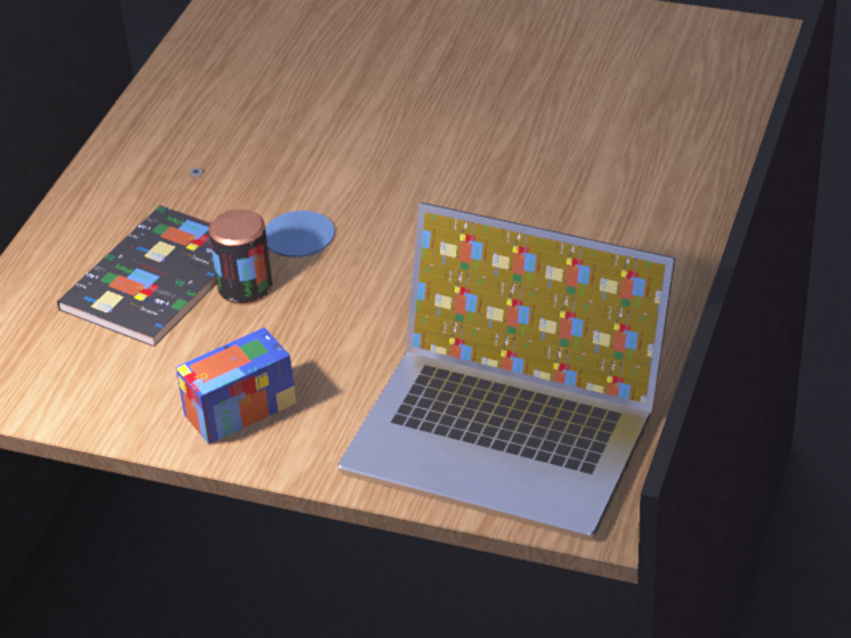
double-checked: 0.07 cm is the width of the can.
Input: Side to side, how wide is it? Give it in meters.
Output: I think there's been a mix-up: it looks like 0.07m, not 0.07 cm.
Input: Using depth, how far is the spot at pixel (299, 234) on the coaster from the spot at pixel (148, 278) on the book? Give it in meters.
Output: ~0.22m
